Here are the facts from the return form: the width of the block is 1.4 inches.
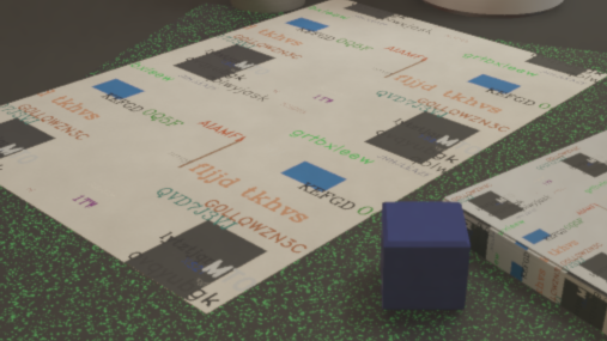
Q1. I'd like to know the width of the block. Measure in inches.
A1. 1.4

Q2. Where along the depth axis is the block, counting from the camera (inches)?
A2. 13.4

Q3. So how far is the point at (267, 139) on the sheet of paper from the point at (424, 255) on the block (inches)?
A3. 7.3

